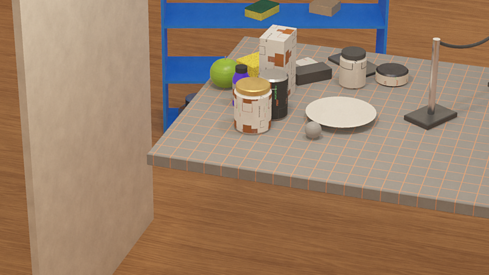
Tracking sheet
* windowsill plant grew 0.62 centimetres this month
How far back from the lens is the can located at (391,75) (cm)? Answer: 332 centimetres
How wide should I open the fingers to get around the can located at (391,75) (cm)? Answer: 8 centimetres
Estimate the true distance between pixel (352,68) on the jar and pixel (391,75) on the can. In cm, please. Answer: 11 centimetres
